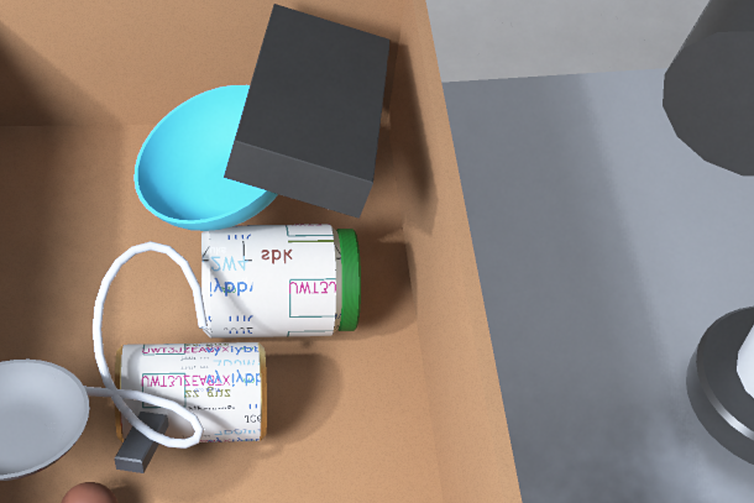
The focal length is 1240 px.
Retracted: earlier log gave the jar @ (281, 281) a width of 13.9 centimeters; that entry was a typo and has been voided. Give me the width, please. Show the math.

Distance from the camera ~ 94.5 cm
Edge pixels: (203, 282), (360, 279)
Apparent size = sqrt((360 - 203)**2 + (282 - 279)**2) = 157 px
Physical size = distance from the camera * apparent size / focal length = 94.5 * 157 / 1240 = 12.0 cm
